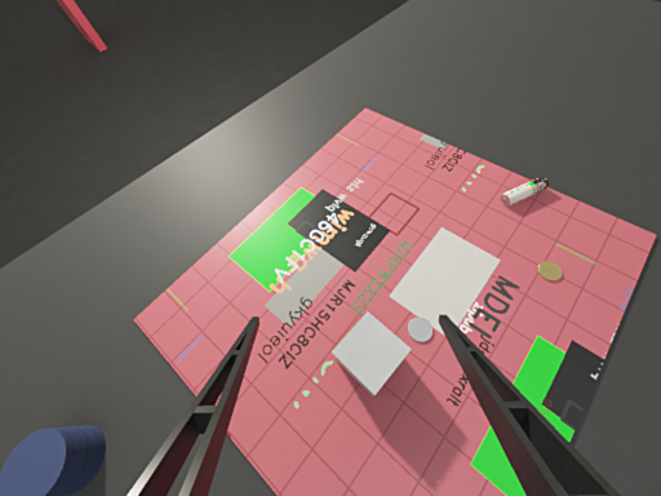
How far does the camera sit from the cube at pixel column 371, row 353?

~21.7 centimeters

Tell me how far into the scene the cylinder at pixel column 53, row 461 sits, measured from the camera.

~20.9 centimeters

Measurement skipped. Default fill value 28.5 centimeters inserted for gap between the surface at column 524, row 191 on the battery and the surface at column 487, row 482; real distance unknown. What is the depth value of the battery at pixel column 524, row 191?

~30.6 centimeters

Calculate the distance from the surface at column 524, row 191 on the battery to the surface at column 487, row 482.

~26.5 centimeters

